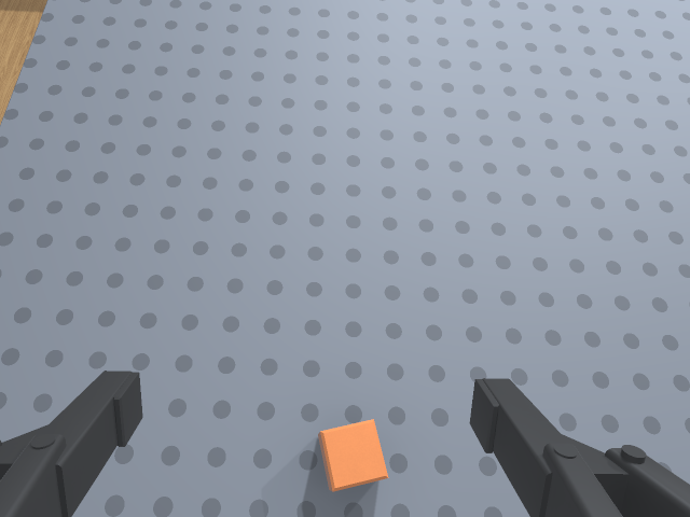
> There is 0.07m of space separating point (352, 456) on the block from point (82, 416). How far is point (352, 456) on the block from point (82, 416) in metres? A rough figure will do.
0.07m
